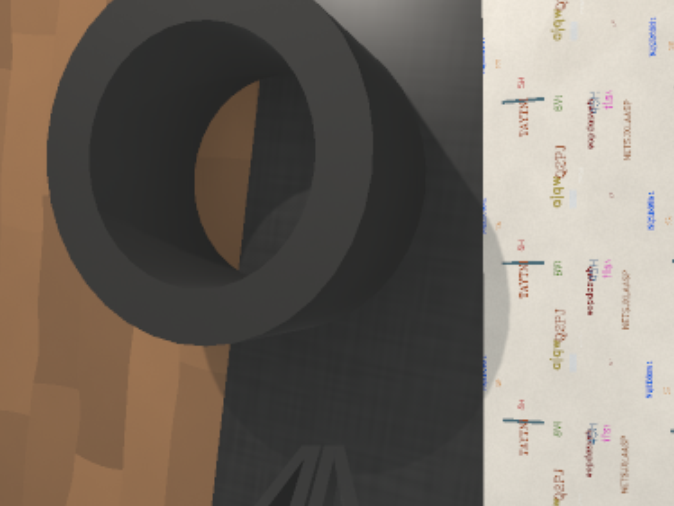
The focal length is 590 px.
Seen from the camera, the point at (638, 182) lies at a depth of 6.7 inches.
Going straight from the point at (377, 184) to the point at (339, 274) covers 1 inch.
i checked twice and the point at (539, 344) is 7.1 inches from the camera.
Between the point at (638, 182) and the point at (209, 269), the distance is 5.7 inches.
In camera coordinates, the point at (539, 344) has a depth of 7.1 inches.
